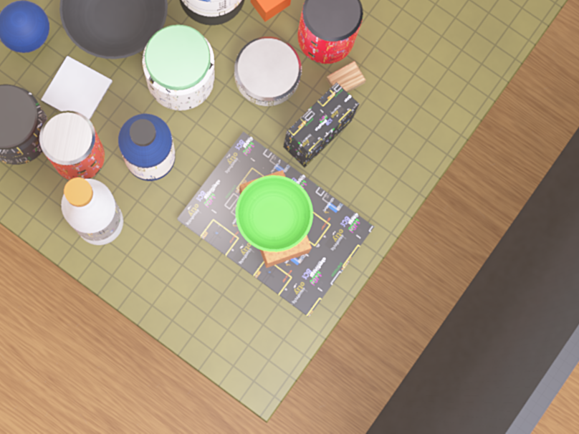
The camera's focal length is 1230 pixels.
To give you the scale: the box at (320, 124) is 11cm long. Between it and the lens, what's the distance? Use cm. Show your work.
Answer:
True span = 11.0 cm (from the question)
Edge pixels: (290, 154), (350, 95)
Span in pixels = sqrt((350 - 290)**2 + (154 - 95)**2) = 84 px
Depth = focal length * true span / span in pixels = 1230 * 11.0 / 84 = 161.1 cm
